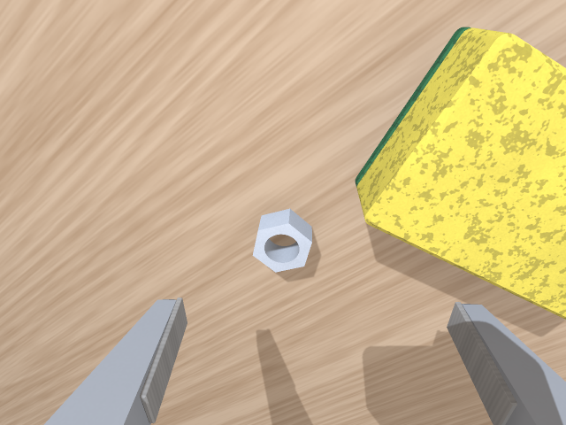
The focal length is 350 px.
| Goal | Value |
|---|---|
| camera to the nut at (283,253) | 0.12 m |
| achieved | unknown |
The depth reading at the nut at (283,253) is 0.176 m.
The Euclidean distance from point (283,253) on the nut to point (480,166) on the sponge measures 0.096 m.
